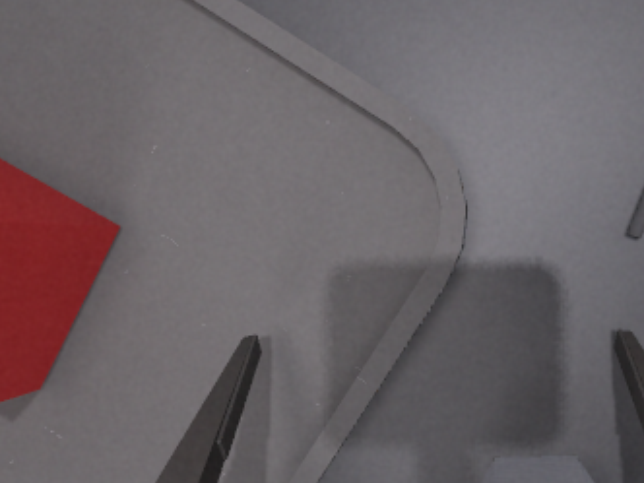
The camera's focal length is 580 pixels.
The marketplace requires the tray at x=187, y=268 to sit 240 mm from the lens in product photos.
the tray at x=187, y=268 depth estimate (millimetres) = 176
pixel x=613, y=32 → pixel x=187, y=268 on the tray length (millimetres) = 135
